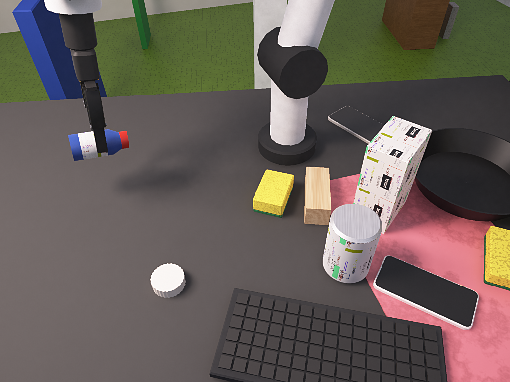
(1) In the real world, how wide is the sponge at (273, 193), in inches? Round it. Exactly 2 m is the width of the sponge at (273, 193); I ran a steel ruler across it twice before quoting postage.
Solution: Roughly 2 inches. The 2 m figure must have the wrong number or unit.
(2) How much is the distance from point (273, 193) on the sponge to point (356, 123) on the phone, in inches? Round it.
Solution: Roughly 12 inches
